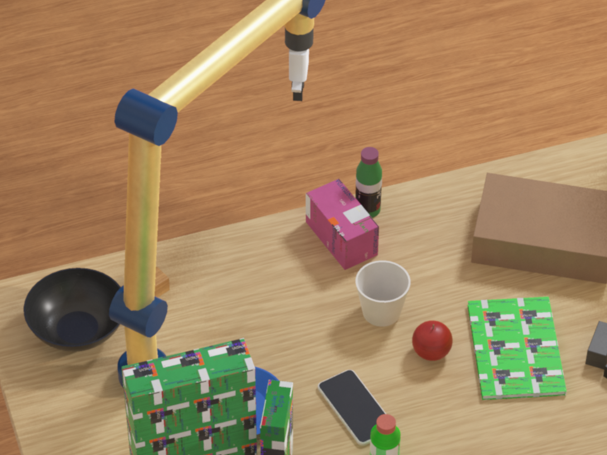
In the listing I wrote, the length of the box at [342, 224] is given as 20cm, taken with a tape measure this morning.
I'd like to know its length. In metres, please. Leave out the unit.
0.2
